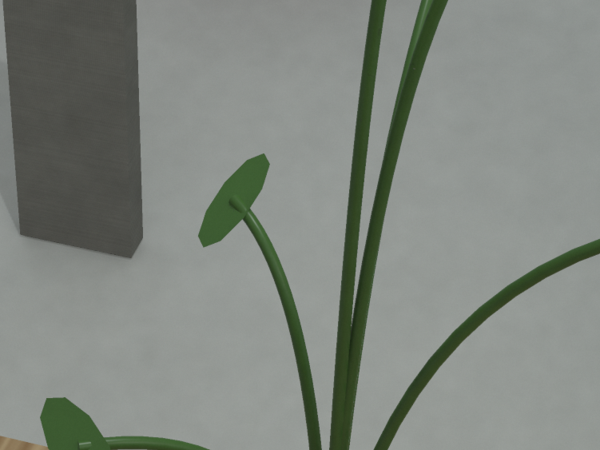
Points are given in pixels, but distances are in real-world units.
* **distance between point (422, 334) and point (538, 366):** 12.6 centimeters
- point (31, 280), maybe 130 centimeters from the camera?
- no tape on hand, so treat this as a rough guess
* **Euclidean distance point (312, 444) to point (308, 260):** 160.8 centimeters
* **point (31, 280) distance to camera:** 223.9 centimeters
